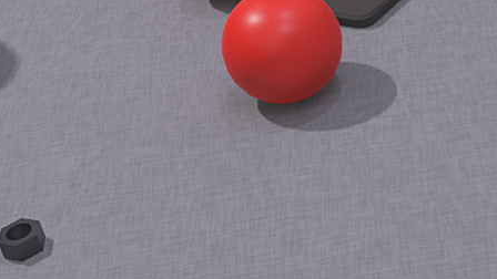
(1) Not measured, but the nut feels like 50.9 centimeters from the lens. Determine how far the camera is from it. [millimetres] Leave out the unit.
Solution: 595
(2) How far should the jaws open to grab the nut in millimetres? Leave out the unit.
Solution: 21
